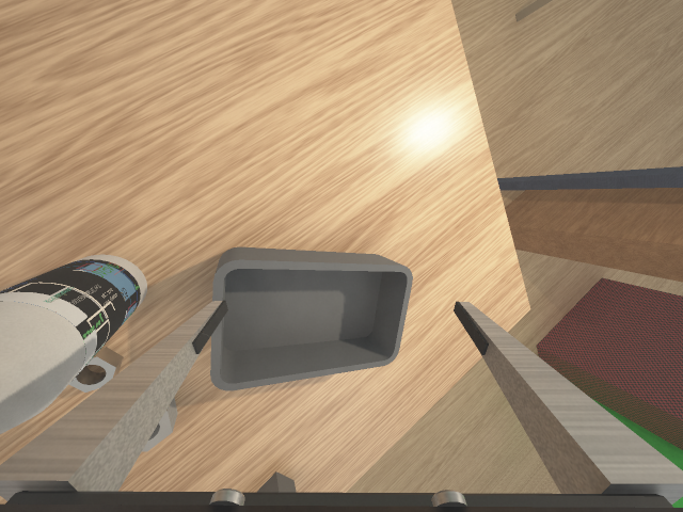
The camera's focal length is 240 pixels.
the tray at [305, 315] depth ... 0.245 m.
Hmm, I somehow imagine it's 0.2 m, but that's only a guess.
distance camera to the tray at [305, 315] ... 0.245 m.
